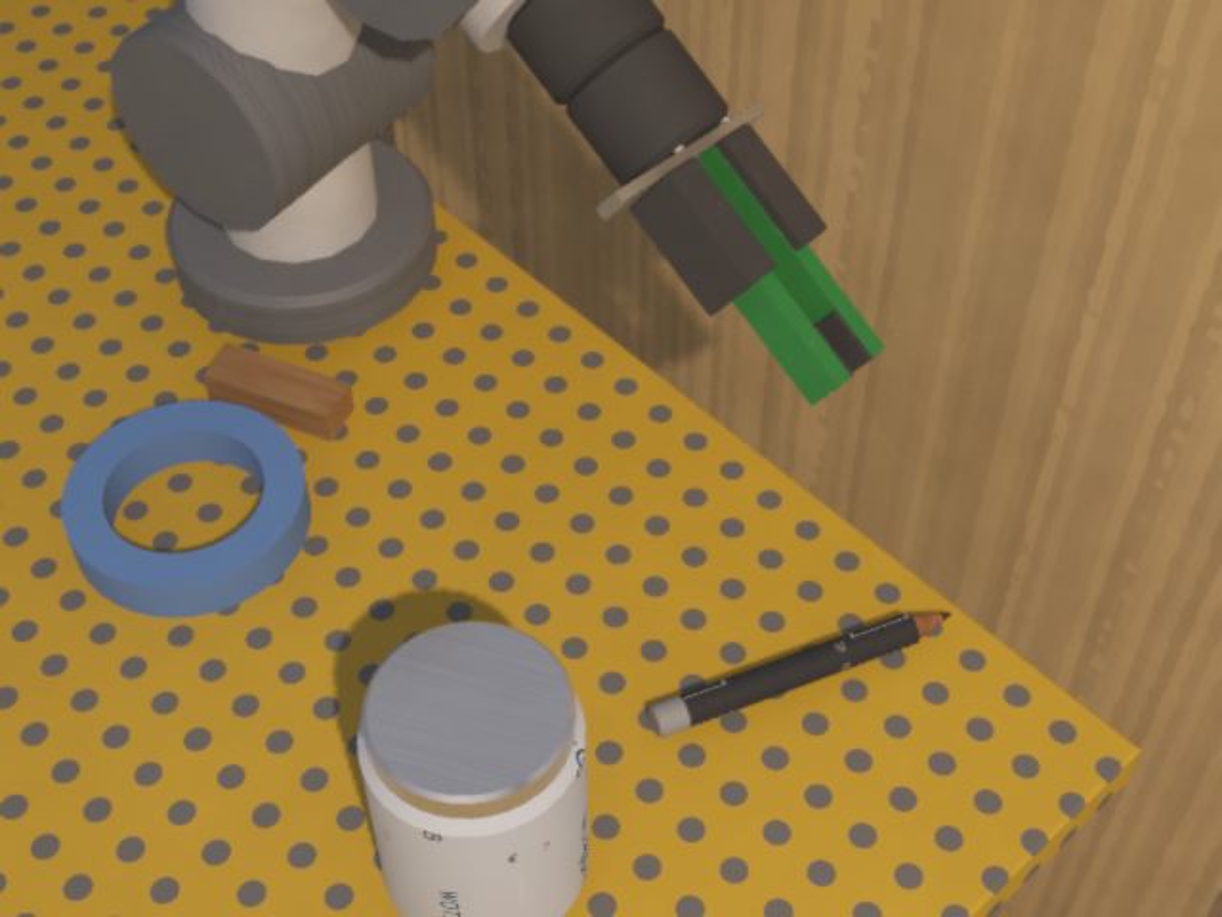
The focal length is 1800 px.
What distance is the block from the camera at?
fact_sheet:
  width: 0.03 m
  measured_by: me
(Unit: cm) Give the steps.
Physical span = 3.0 cm, as given
Edges: (269, 417), (288, 364)
Apparent span = sqrt((288 - 269)^2 + (417 - 364)^2) = 56 px
Depth = focal length * physical span / apparent span = 1800 * 3.0 / 56 = 96.4 cm
